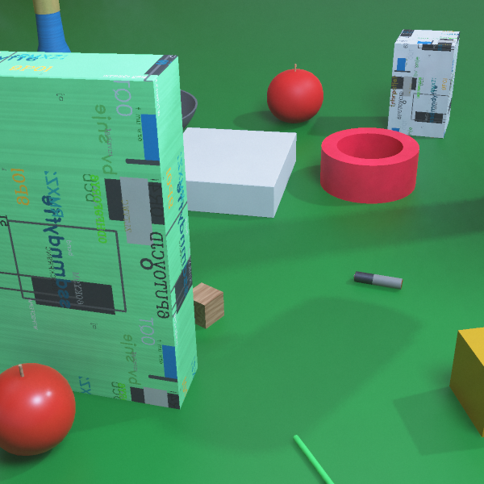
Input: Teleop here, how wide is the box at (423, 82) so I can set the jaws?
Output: 7.6cm
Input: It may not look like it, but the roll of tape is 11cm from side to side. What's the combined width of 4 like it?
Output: 44cm
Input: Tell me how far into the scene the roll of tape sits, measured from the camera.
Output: 86.8cm
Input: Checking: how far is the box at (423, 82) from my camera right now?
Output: 100.5cm
